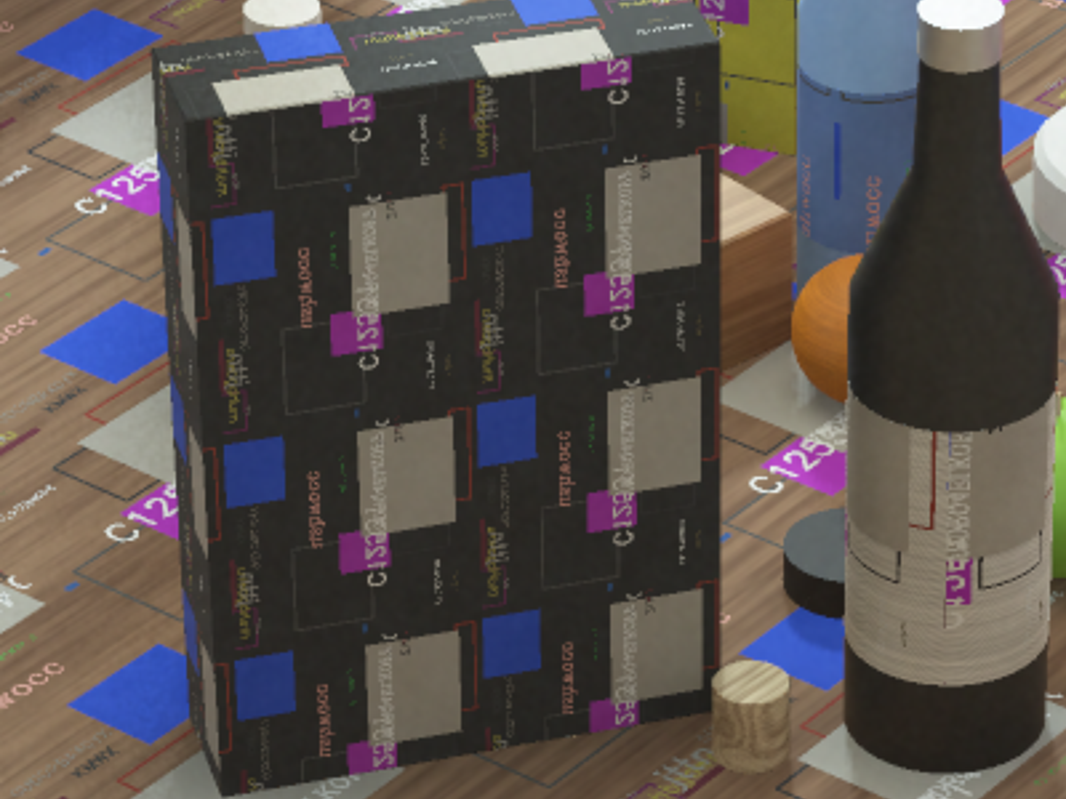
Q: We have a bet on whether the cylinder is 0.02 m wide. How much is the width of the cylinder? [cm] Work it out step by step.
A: Distance: about 225.0 cm
Edges: (712, 716), (787, 716)
Apparent size = 787 - 712 = 75 px
Focal length: about 6110 px
True size = distance * apparent size / focal length = 225.0 * 75 / 6110 = 2.8 cm
